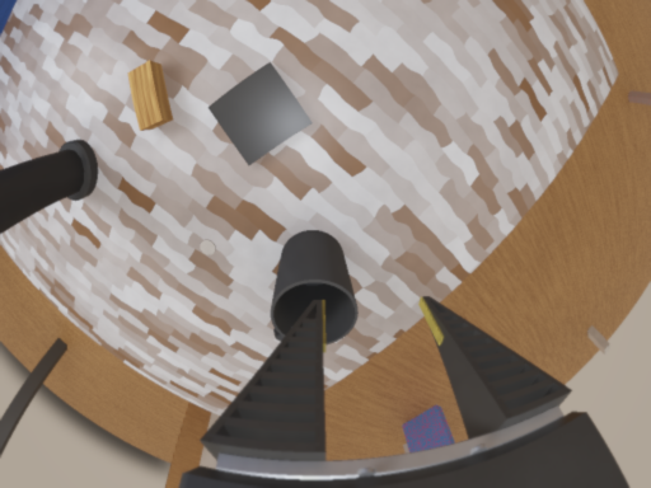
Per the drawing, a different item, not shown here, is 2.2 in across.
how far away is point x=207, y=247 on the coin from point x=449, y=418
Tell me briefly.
My estimate is 109.9 in.

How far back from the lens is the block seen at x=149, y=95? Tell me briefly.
Maybe 8.6 in.

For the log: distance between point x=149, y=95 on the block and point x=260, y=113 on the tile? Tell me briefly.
About 5.2 in apart.

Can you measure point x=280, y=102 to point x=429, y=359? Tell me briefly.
Approximately 68.9 in.

